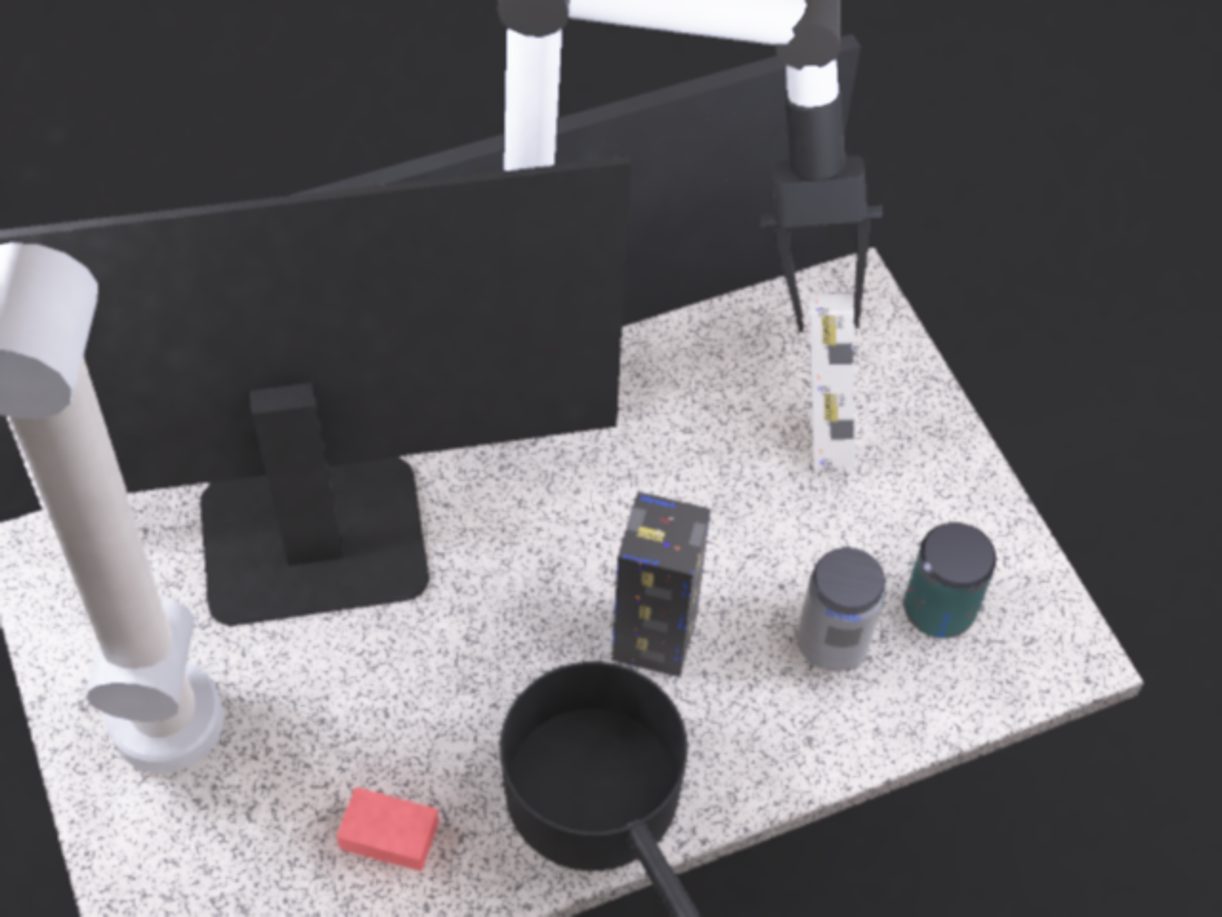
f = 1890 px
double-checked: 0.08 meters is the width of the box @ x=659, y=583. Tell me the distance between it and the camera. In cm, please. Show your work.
Actual span = 8.0 cm (as stated)
Opposite edges: (616, 578), (699, 590)
Span in pixels = sqrt((699 - 616)**2 + (590 - 578)**2) = 84 px
Depth = focal length * actual span / span in pixels = 1890 * 8.0 / 84 = 180.0 cm
